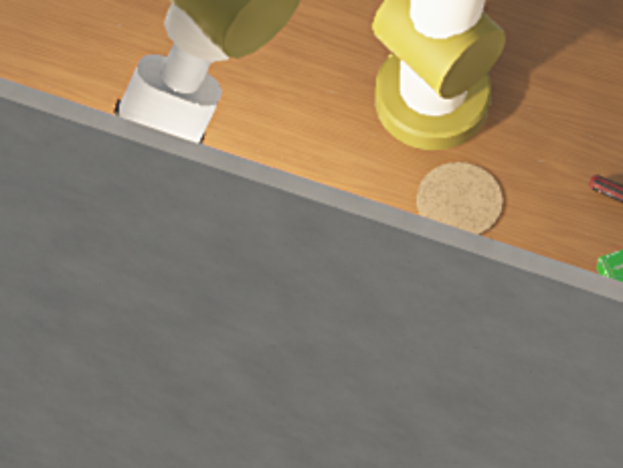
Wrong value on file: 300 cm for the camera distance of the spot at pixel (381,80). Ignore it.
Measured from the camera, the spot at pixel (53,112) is 305 cm away.
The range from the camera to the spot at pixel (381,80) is 367 cm.
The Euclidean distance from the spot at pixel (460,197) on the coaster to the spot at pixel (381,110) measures 14 cm.
